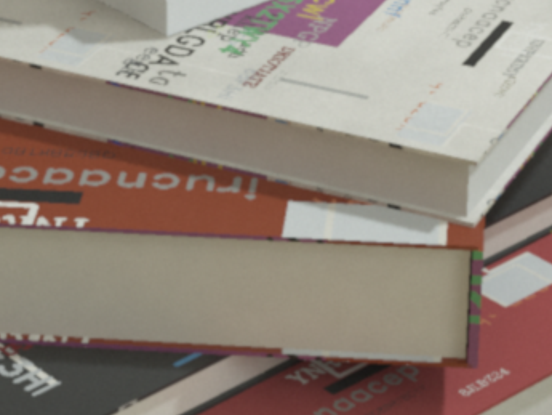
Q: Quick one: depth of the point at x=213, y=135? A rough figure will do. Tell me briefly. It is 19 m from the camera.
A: That 19 m doesn't fit this picture. I'd estimate 19 inches.
